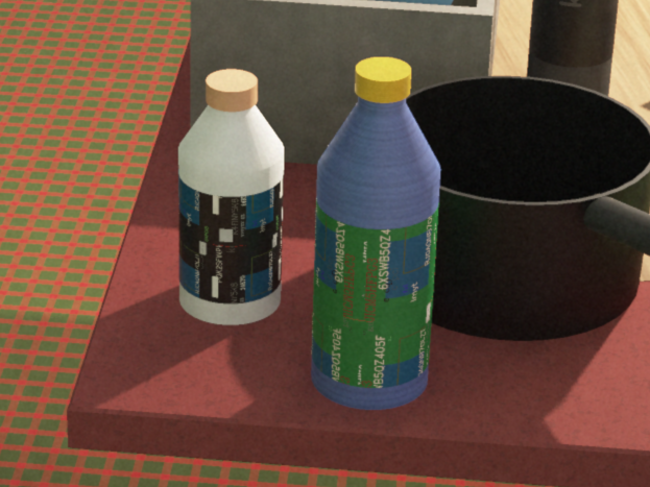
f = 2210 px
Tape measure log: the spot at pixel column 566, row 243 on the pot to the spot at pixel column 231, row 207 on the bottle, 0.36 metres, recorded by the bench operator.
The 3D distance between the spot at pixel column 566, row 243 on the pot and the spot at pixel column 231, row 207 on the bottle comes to 0.36 metres.
